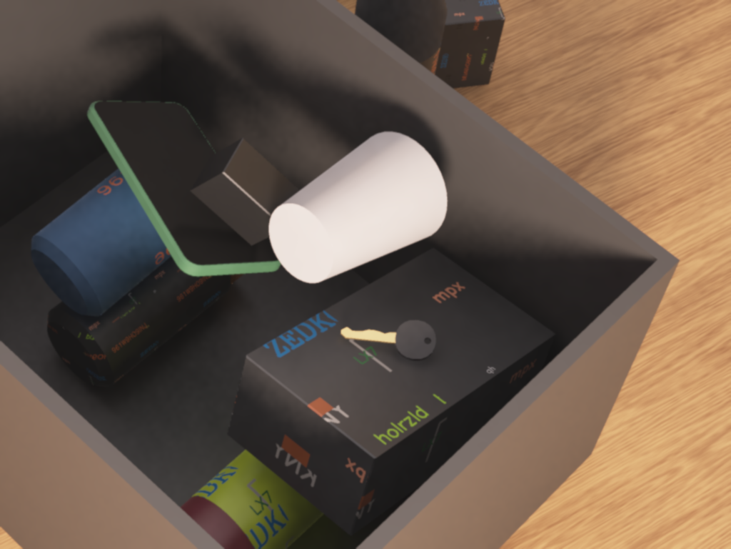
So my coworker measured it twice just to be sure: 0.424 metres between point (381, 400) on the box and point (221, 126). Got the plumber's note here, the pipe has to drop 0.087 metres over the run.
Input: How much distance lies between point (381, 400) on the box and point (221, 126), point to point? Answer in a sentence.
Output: From point (381, 400) on the box to point (221, 126) it is 0.424 metres.
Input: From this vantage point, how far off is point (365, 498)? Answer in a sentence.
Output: The distance from the camera to point (365, 498) is 1.226 metres.
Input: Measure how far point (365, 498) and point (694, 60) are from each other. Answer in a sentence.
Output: The Euclidean distance from point (365, 498) to point (694, 60) measures 0.747 metres.
